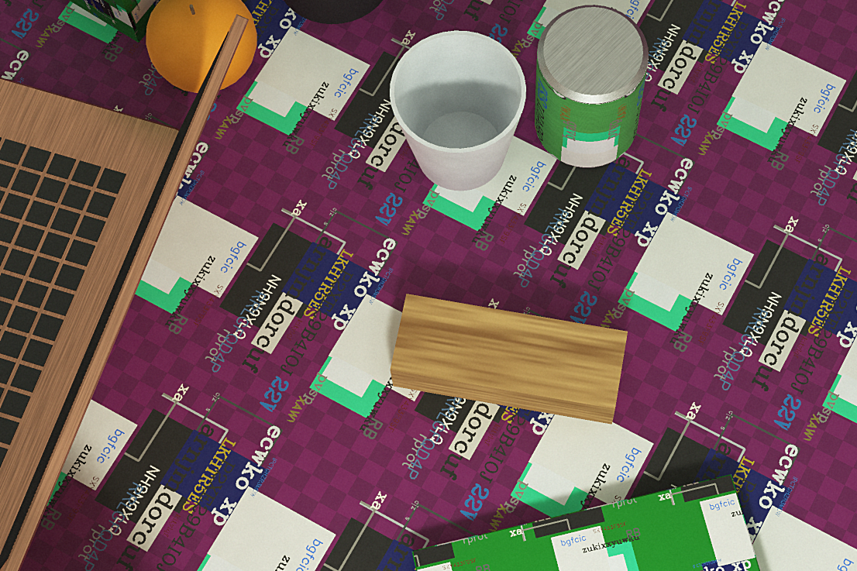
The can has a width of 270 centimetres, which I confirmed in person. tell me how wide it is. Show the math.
270 centimetres can't be right, so I'll go by the picture.
Distance from the camera ≈ 117.3 cm
Opposite edges: (536, 78), (643, 93)
Size in the image = √((643 − 536)² + (93 − 78)²) = 108 px
Focal length ≈ 1770 px
True size = distance from the camera × size in the image / focal length = 117.3 × 108 / 1770 = 7.2 cm
